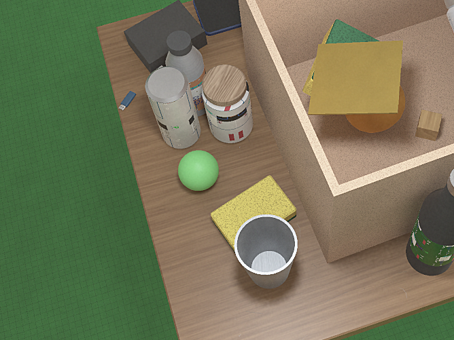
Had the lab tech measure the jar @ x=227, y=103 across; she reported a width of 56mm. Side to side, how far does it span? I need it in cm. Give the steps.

True size = 5.6 cm (your figure)
So the width is 5.6 cm.
